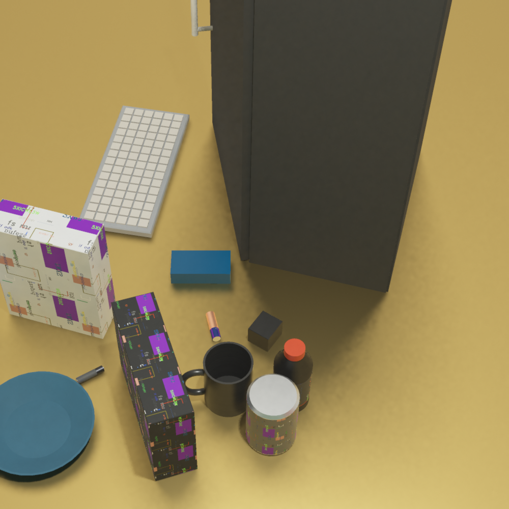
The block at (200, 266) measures 0.06 meters across.
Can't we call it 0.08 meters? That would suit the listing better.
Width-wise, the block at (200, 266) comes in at 0.06 meters.
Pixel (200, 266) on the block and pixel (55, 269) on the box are 0.27 meters apart.
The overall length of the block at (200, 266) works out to 0.1 meters.
